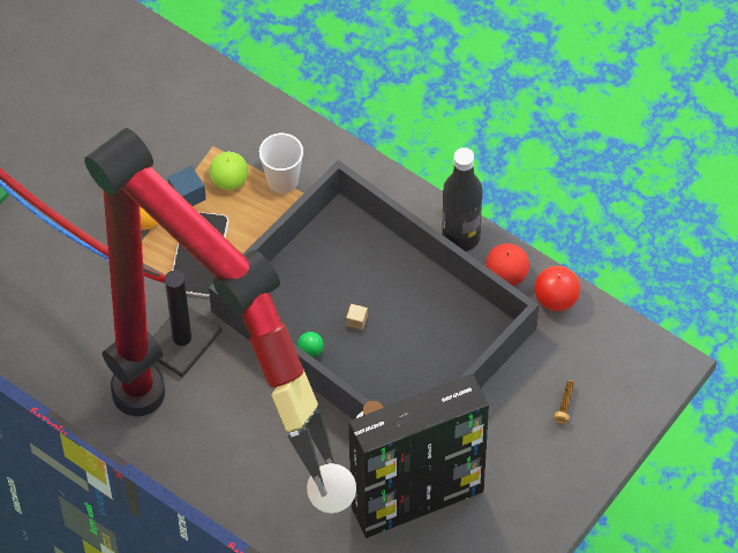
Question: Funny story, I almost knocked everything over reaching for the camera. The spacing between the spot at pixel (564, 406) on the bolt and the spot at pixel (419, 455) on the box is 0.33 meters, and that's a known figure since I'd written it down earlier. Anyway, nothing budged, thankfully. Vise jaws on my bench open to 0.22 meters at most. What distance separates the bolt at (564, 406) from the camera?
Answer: 4.38 meters

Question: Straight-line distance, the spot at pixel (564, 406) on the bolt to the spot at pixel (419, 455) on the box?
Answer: 0.33 meters

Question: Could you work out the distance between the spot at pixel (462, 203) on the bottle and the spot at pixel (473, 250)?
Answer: 0.14 meters

